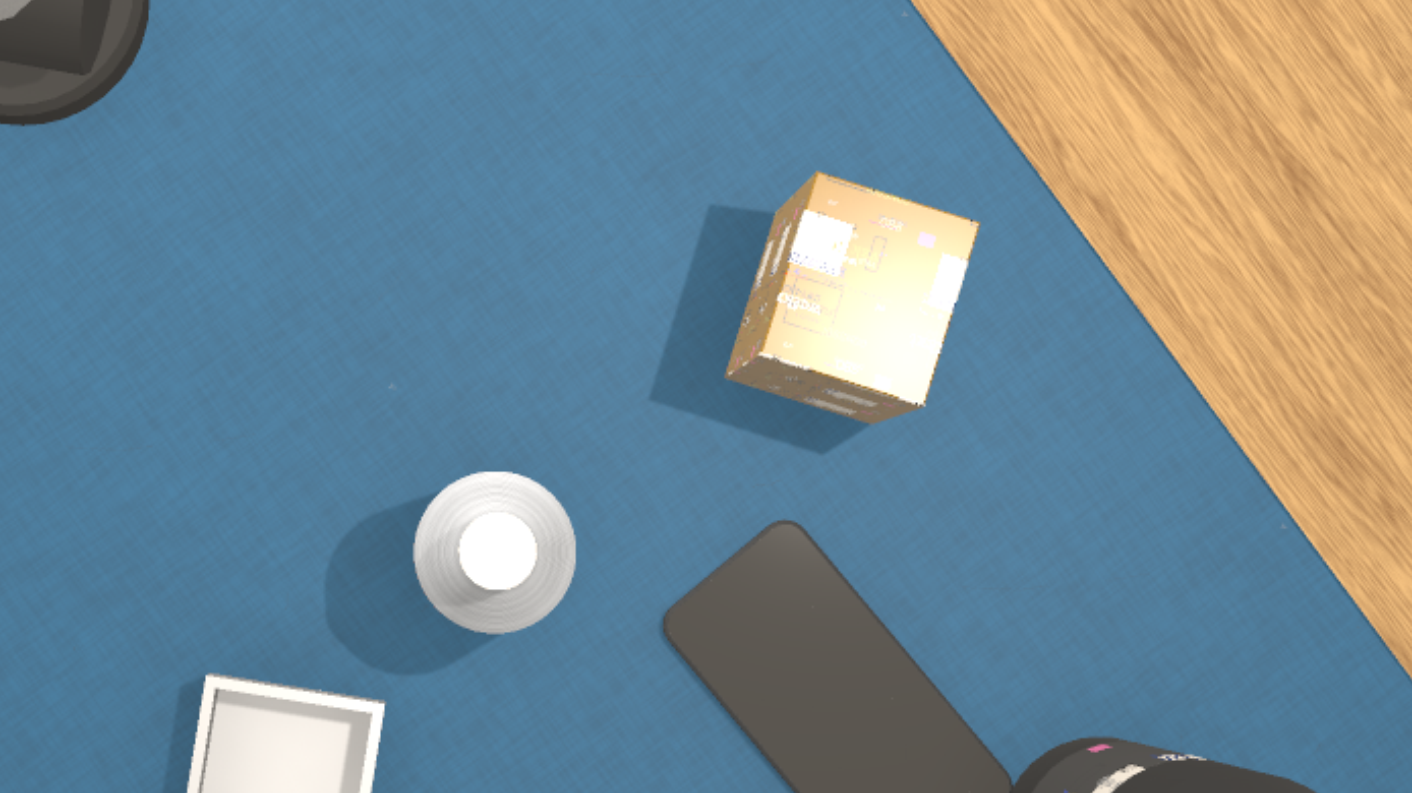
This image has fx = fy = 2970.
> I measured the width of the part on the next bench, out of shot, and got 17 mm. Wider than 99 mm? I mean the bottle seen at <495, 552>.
no
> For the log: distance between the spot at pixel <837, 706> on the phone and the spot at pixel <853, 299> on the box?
about 208 mm
